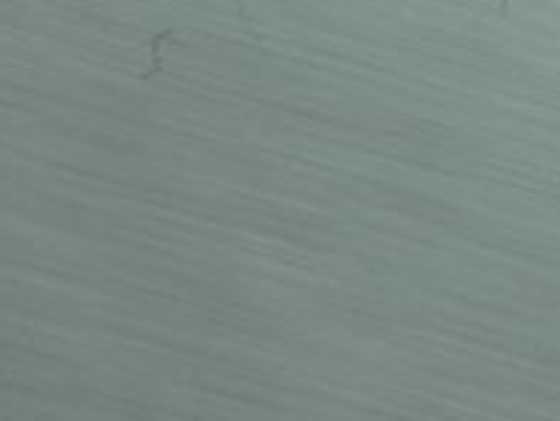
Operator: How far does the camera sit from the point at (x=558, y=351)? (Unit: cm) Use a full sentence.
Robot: Along the camera's viewing axis, the point at (x=558, y=351) is 21 centimeters out.
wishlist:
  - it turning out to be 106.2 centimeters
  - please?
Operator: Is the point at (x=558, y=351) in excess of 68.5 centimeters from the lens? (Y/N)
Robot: N
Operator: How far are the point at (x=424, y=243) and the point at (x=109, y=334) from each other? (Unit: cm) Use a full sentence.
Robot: The vector from the point at (x=424, y=243) to the point at (x=109, y=334) has a length of 4.4 centimeters.
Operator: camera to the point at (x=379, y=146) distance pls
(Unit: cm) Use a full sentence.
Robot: The distance between the lens and the point at (x=379, y=146) is 20.7 centimeters.
